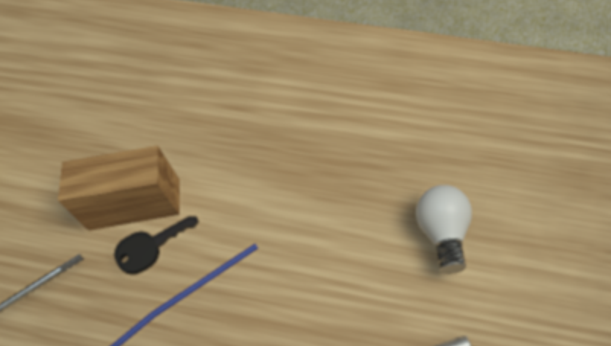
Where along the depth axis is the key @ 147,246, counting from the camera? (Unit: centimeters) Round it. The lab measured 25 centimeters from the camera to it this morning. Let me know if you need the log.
25

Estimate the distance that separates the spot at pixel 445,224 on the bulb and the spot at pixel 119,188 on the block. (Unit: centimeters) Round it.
11

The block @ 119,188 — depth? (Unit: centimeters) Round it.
24

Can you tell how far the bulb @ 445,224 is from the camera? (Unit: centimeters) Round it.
22

